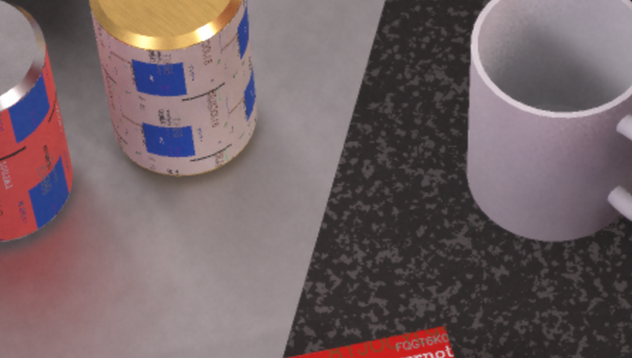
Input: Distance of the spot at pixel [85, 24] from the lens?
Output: 119.9 centimetres
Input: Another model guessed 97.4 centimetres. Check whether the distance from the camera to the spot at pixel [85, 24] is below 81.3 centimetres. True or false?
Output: false
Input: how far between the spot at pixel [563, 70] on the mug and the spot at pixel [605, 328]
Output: 13.5 centimetres
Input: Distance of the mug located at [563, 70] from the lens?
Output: 113 centimetres
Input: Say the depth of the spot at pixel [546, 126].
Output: 103.6 centimetres
